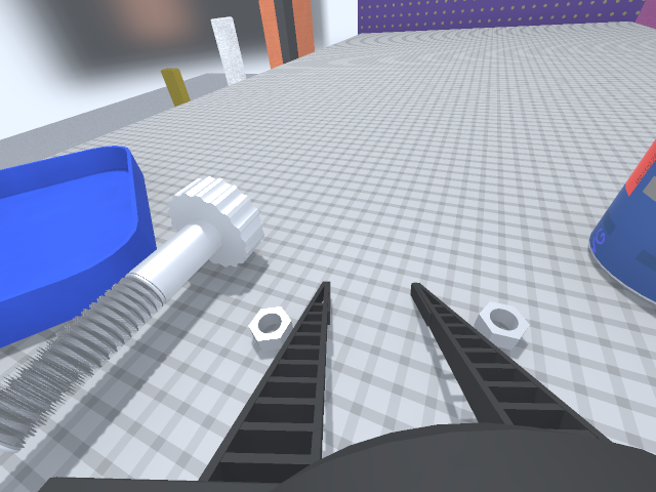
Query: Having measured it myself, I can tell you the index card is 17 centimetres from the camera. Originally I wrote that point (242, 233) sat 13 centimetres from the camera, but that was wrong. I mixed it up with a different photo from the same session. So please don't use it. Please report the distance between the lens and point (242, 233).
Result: 14.1 centimetres.
